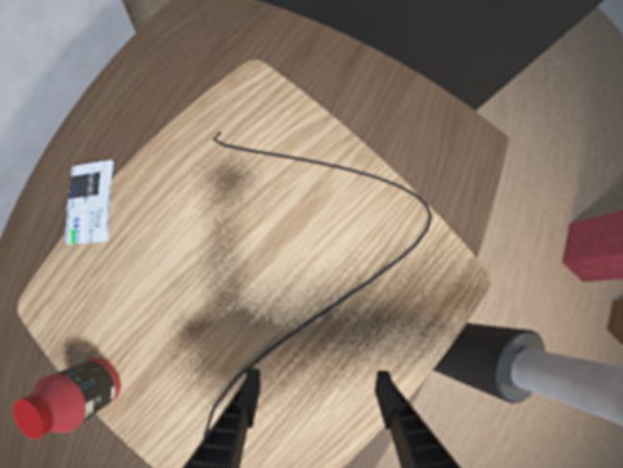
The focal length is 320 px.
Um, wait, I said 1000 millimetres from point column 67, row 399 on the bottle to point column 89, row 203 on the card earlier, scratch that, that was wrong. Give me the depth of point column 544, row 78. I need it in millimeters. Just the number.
1340
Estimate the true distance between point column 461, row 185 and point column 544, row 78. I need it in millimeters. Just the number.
1771
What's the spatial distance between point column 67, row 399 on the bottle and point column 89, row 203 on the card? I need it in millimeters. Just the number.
194
